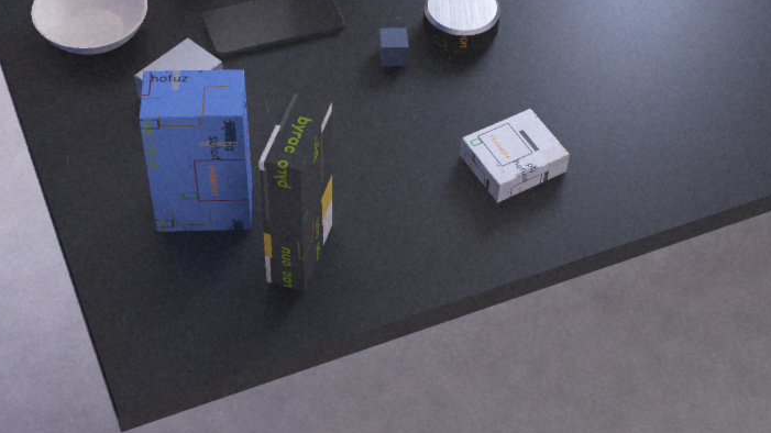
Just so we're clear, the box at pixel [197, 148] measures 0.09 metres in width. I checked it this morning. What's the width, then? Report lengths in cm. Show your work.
Actual span = 9.0 cm, as given
There's nothing to calculate: the width is 9.0 cm.
